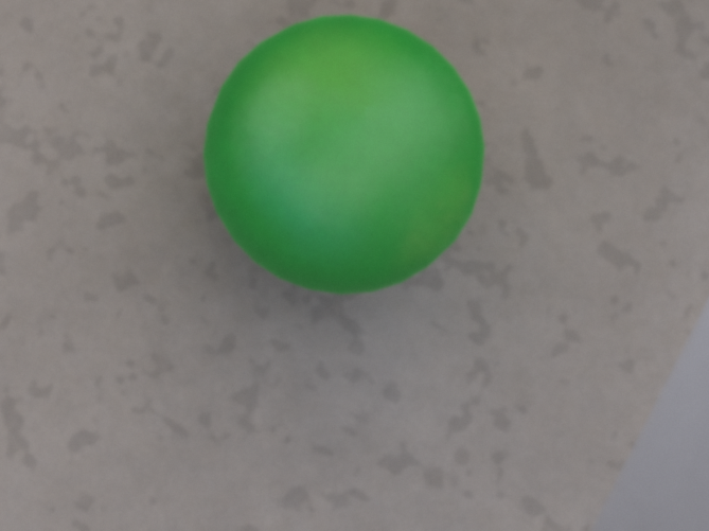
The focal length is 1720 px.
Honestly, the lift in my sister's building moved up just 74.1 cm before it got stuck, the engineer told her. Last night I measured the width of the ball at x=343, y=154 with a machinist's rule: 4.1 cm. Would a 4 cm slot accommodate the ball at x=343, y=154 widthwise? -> nope
